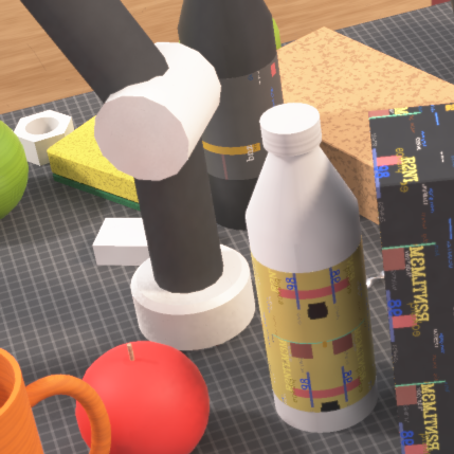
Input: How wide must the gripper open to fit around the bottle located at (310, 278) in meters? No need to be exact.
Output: About 0.06 metres.
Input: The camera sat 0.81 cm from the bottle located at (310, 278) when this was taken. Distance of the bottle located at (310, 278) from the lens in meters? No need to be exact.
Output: Roughly 0.81 metres. The 0.81 cm figure must have the wrong number or unit.
